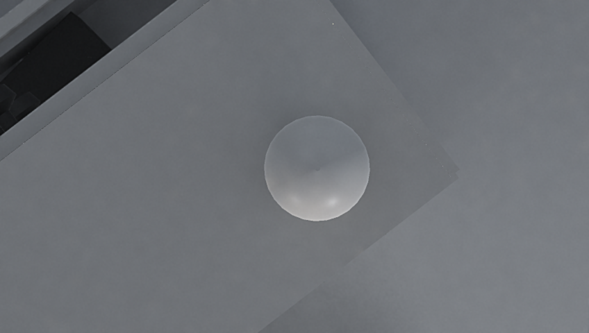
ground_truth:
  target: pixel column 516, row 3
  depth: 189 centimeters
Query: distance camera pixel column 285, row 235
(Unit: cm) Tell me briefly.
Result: Depth: 134.1 centimeters.
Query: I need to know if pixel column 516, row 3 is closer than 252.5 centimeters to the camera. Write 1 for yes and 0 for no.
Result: 1
